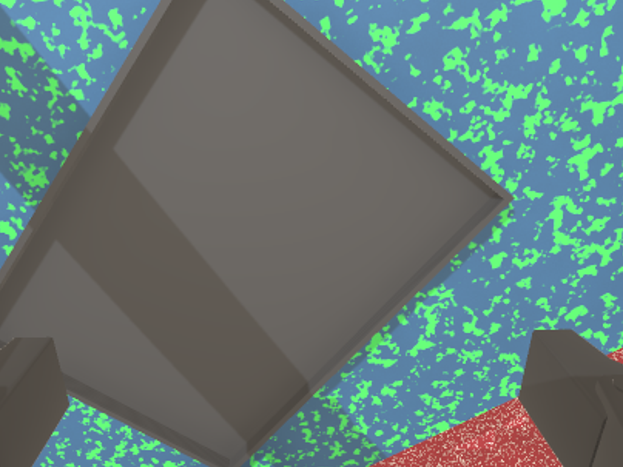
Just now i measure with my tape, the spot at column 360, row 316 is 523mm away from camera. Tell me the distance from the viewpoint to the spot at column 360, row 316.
The depth is 523mm.
